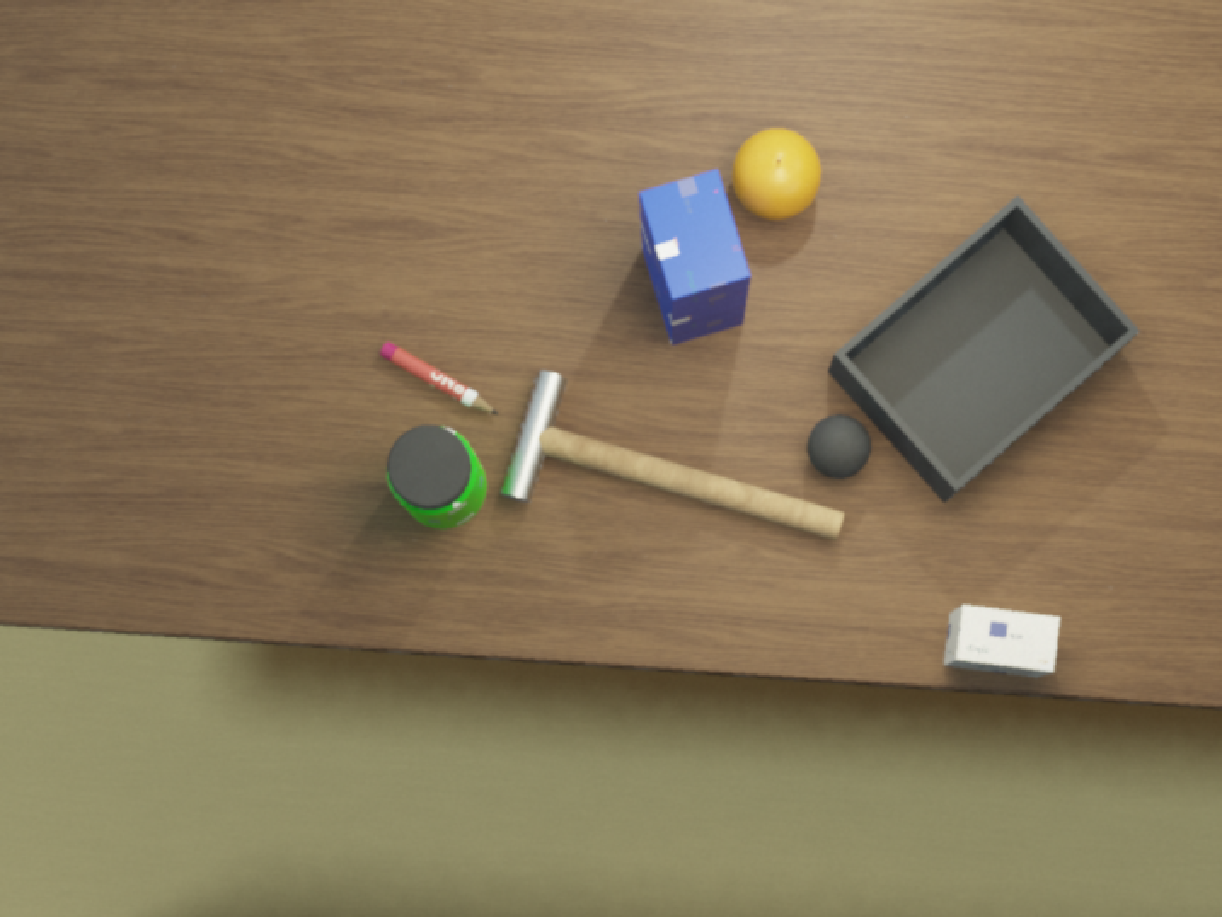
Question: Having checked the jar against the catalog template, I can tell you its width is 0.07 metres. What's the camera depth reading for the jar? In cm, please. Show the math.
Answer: True size: about 7.0 cm (as stated)
Edge pixels: (400, 500), (472, 452)
Apparent size = sqrt((472 - 400)^2 + (500 - 452)^2) = 87 px
Focal length: about 2030 px
Distance from the camera = focal length * true size / apparent size = 2030 * 7.0 / 87 = 163.3 cm
